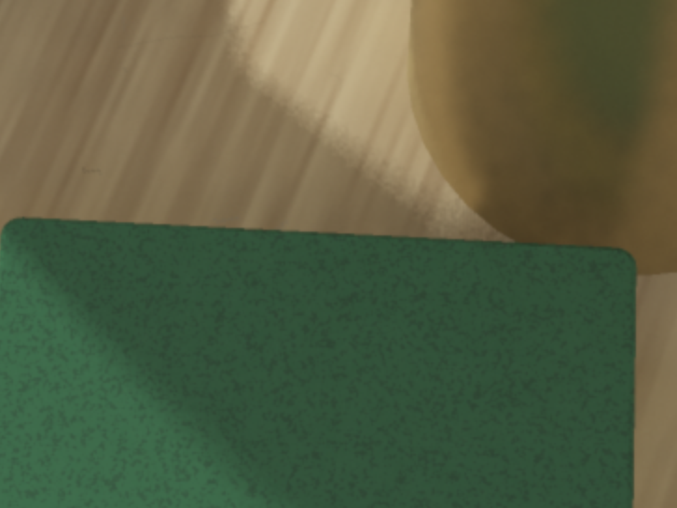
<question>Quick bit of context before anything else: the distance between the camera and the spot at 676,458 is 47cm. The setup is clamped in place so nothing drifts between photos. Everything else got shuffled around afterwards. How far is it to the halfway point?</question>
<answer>23.5cm</answer>
